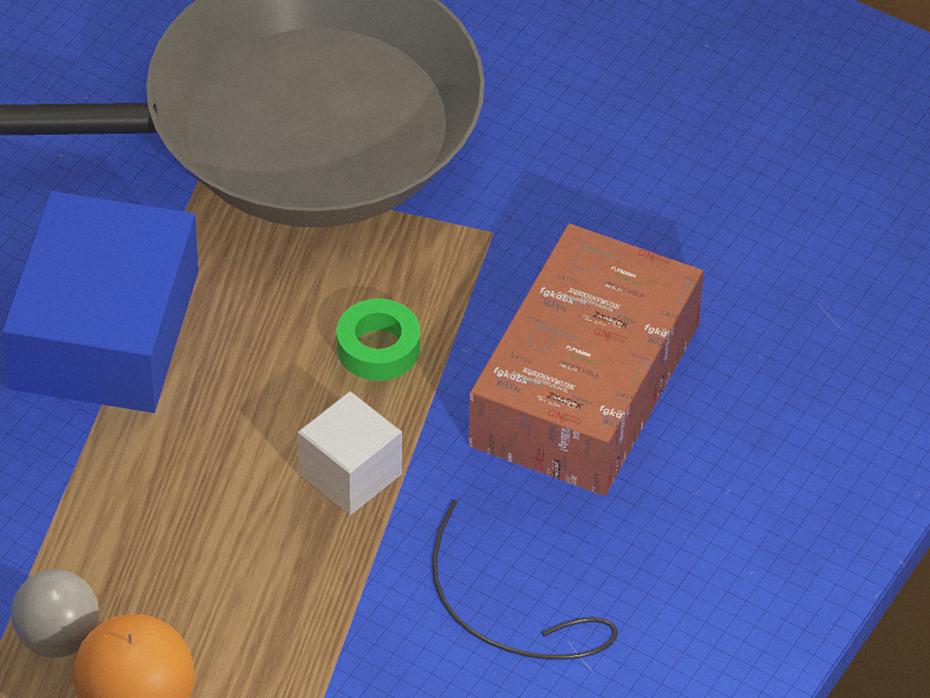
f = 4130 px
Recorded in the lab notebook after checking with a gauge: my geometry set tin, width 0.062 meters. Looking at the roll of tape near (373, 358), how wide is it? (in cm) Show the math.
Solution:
Distance ~ 281.1 cm
Edge pixels: (337, 339), (419, 339)
Span in pixels = 419 - 337 = 82 px
Real span = distance * span in pixels / focal length = 281.1 * 82 / 4130 = 5.6 cm
